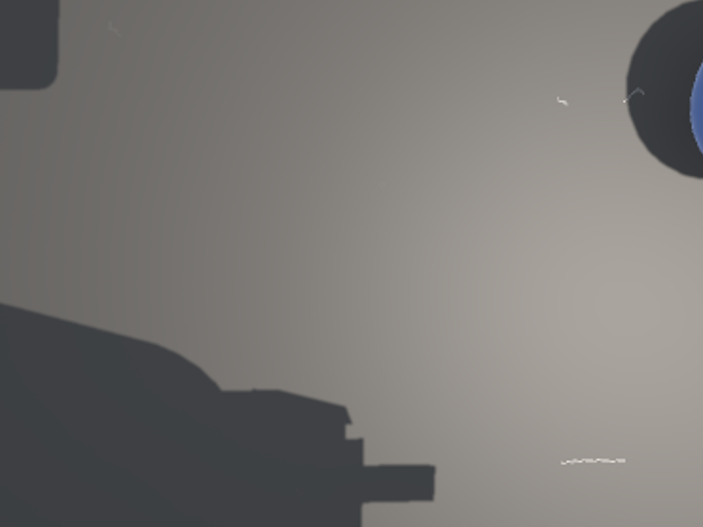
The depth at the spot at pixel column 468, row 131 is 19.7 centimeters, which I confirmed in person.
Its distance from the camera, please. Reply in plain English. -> 19.7 centimeters, going by the figure you gave.
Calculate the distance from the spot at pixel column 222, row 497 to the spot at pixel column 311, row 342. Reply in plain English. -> 6.2 centimeters
